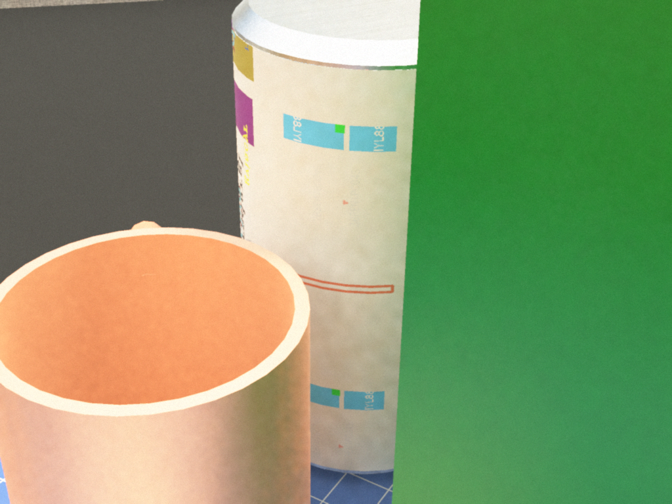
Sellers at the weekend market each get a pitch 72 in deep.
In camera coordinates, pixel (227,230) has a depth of 87 in.
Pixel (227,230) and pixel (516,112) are 82.8 in apart.
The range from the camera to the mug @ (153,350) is 9.6 in.
